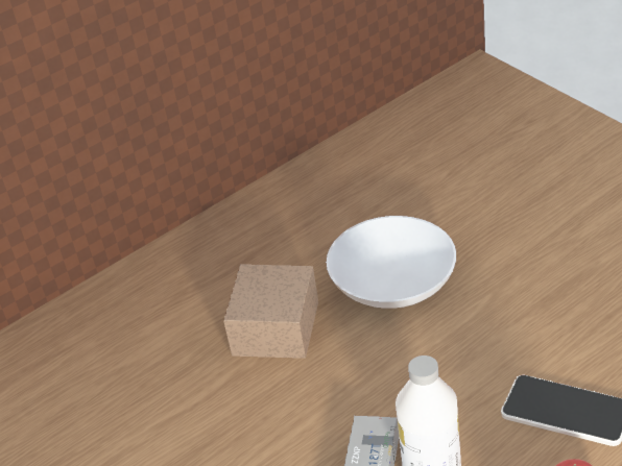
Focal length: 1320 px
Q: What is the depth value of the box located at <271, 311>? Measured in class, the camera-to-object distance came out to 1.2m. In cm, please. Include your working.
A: Depth = 120.0 cm (given)
There's nothing to calculate: the depth is 120.0 cm.
